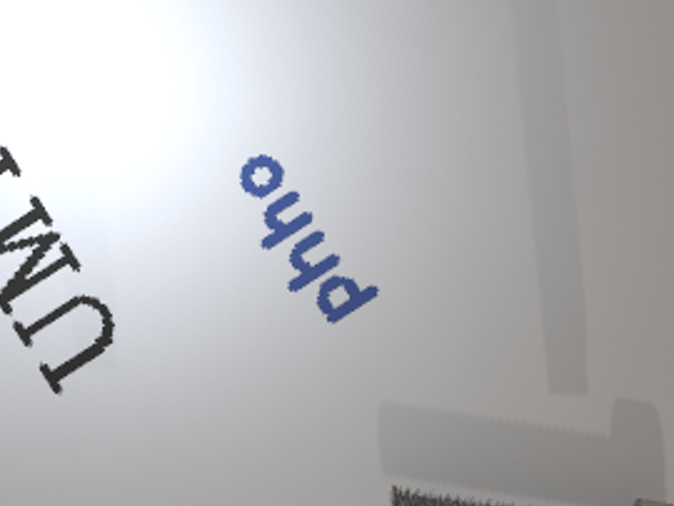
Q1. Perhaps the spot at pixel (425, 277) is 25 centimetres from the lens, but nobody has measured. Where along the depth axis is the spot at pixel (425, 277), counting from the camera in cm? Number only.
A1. 20.1

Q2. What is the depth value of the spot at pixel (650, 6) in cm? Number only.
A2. 19.8

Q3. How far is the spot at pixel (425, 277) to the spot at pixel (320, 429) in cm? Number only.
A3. 3.2

